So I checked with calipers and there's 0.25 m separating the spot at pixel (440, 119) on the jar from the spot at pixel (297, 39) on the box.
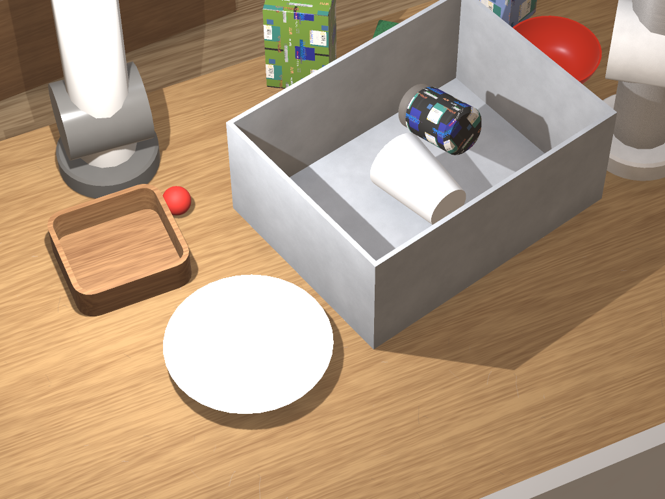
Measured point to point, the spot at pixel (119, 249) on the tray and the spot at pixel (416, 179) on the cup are 0.38 m apart.
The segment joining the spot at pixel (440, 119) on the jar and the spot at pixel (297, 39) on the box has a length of 0.25 m.
